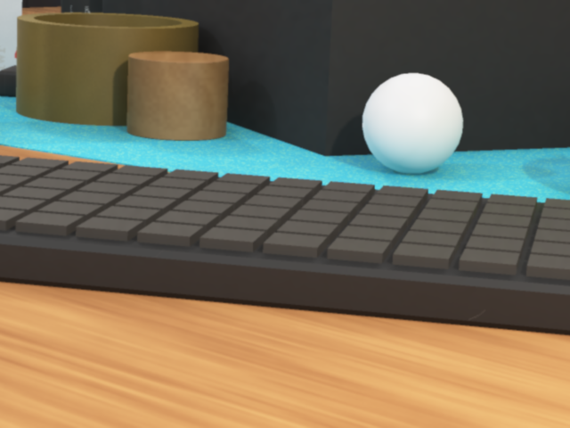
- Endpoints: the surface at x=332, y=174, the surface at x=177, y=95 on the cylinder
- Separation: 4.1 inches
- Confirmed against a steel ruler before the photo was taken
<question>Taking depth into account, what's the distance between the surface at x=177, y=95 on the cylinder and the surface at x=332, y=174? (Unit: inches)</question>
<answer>Using the given value, 4.1 inches.</answer>
